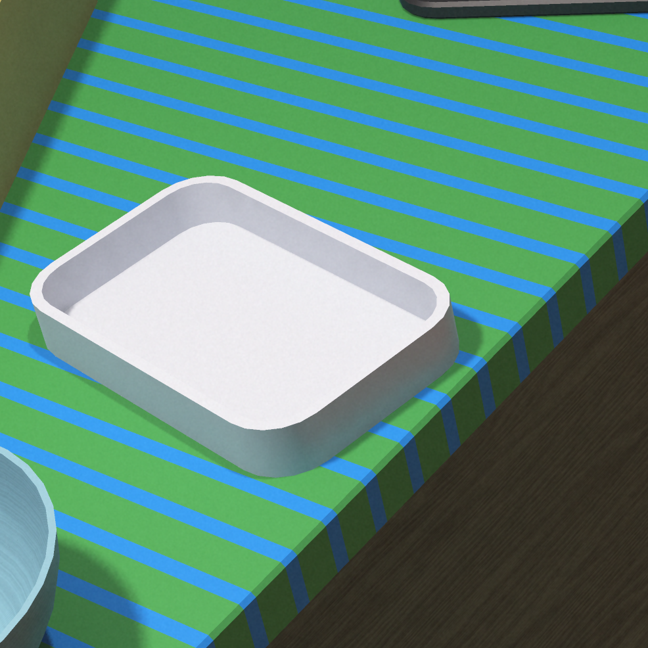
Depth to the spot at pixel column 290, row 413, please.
1078 millimeters
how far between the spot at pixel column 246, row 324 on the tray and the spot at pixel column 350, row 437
100 millimeters
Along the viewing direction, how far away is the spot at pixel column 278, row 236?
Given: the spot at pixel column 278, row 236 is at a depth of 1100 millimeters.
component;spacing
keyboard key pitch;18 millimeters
1100 millimeters
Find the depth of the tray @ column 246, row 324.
1065 millimeters
